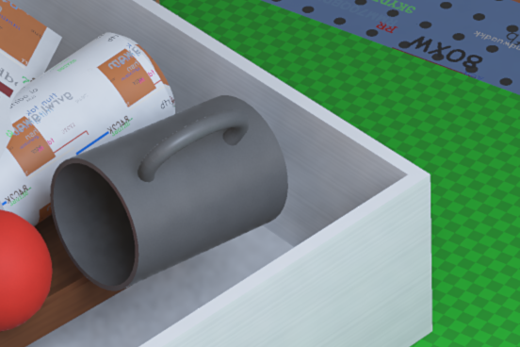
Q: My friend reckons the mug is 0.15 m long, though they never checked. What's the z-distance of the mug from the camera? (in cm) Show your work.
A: Actual size: about 13.7 cm
Edge pixels: (60, 240), (277, 140)
Size in pixels = sqrt((277 - 60)^2 + (240 - 140)^2) = 239 px
Focal length: about 2700 px
Depth = focal length * actual size / size in pixels = 2700 * 13.7 / 239 = 154.8 cm
